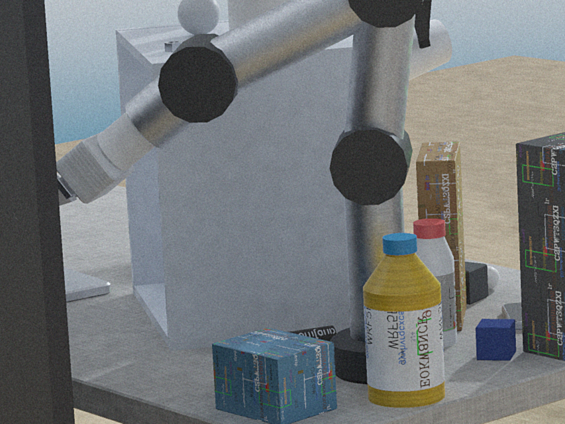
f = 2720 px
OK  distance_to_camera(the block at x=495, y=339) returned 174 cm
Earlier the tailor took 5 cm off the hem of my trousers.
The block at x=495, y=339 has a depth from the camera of 174 cm.
